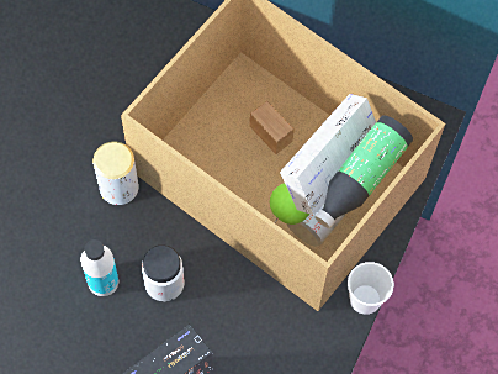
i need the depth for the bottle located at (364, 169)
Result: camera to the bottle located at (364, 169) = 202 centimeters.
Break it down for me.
Distance from the camera ≈ 202.0 cm (from the question)
There's nothing to calculate: the depth is 202.0 cm.
